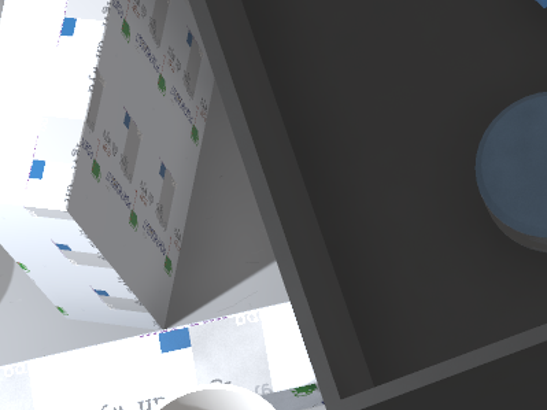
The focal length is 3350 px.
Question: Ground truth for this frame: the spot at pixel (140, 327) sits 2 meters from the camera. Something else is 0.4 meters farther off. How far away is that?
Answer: 2.4 meters

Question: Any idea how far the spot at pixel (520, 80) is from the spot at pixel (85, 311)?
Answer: 0.29 meters

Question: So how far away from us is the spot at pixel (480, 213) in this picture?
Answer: 1.98 meters

